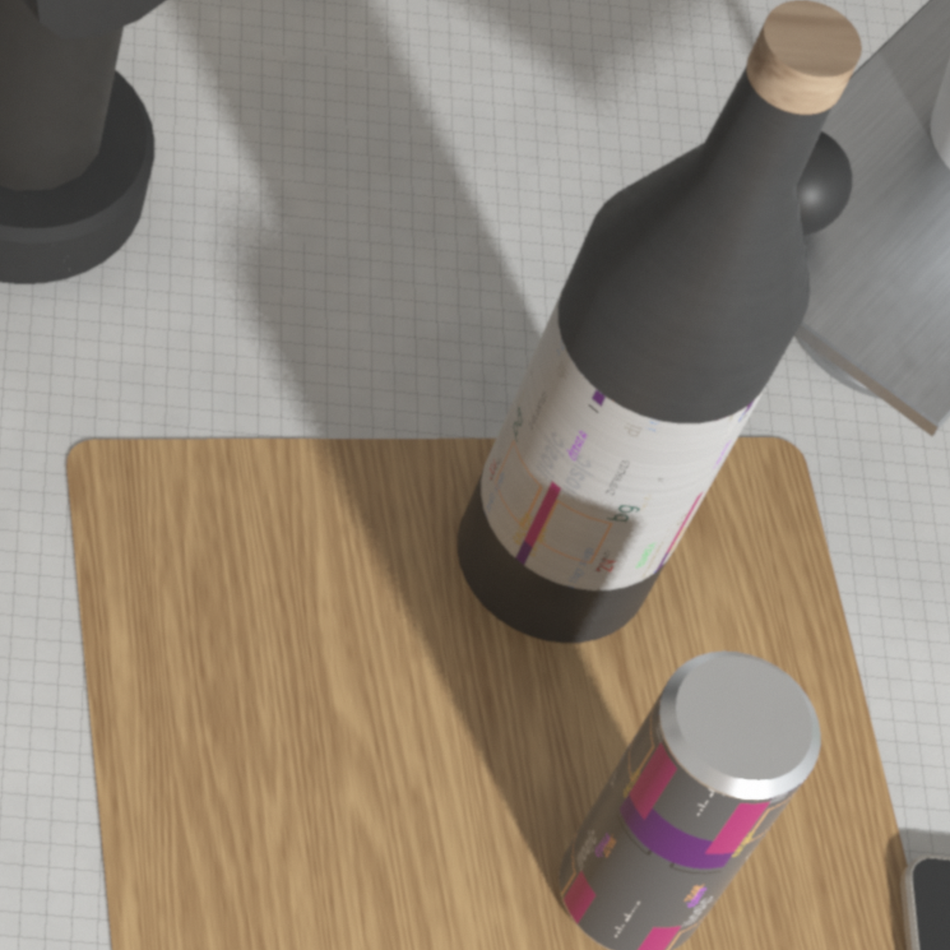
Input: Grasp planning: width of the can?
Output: Probably around 51 millimeters.
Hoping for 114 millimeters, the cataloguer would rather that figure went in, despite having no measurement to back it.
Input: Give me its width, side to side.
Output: Looks like 51 millimeters.
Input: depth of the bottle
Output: 955 millimeters from the camera.
